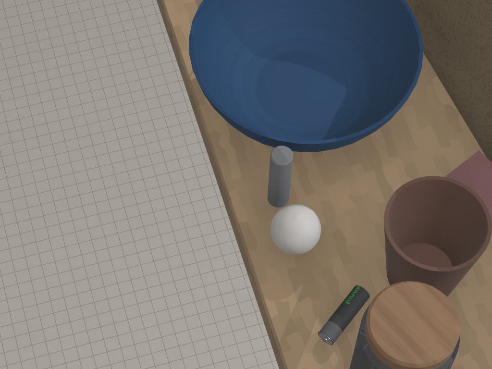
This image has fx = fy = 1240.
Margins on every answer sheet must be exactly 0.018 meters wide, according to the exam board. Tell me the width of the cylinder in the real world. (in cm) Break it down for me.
Distance: about 96.9 cm
Edge pixels: (269, 175), (290, 177)
Span in pixels = sqrt((290 - 269)^2 + (177 - 175)^2) = 21 px
True span = distance * span in pixels / focal length = 96.9 * 21 / 1240 = 1.6 cm
